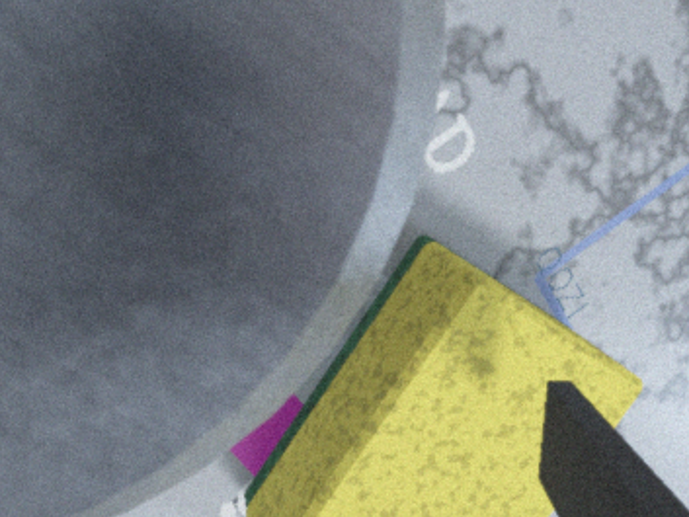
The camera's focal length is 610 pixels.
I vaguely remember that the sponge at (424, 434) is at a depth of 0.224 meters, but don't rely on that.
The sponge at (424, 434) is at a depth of 0.145 meters.
